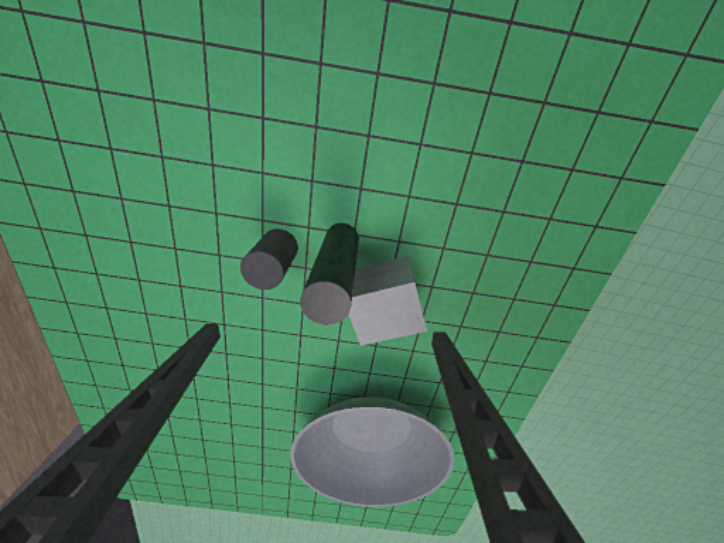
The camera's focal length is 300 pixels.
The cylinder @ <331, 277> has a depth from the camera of 125 millimetres.
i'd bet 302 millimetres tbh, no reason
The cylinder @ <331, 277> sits 125 millimetres from the camera.
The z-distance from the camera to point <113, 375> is 257 millimetres.
